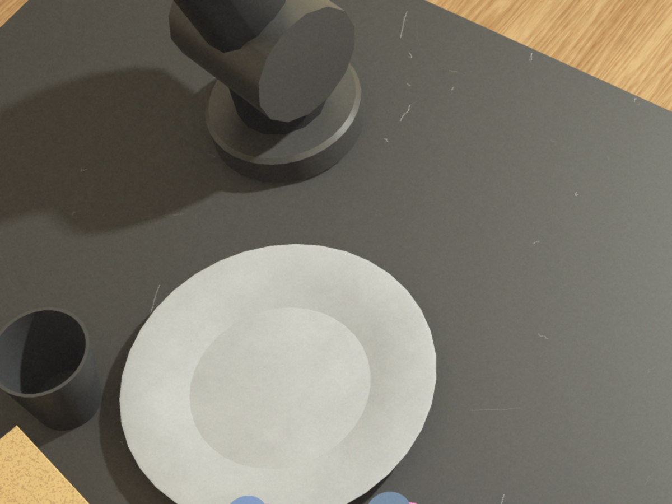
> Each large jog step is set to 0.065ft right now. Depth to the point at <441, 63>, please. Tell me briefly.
Along the camera's viewing axis, the point at <441, 63> is 5ft out.
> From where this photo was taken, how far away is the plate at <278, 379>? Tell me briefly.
The plate at <278, 379> has a depth from the camera of 4.4ft.
